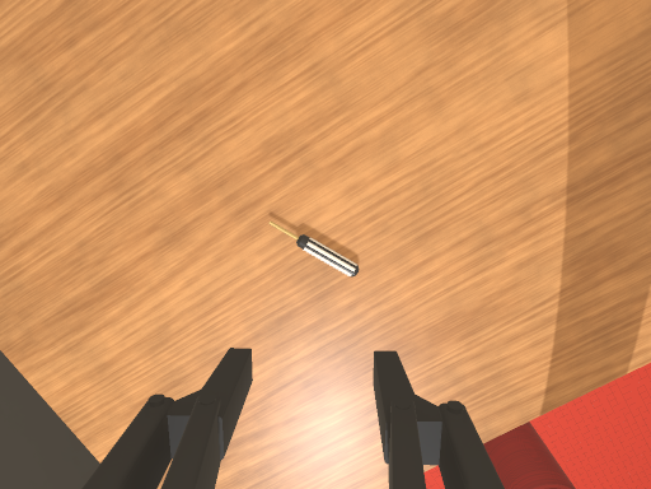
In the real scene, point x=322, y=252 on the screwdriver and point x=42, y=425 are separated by 53.1 cm, point to point.
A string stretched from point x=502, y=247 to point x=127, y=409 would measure 46.4 cm.
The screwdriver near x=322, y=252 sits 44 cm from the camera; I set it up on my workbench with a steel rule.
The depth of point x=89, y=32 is 40.4 cm.
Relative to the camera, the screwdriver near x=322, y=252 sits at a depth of 44 cm.
